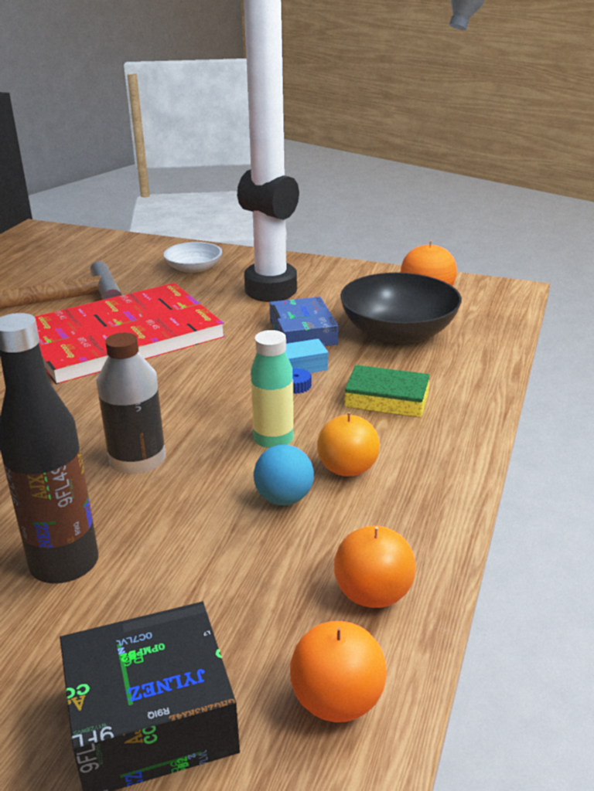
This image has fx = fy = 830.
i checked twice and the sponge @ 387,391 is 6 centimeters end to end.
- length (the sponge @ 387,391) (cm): 6
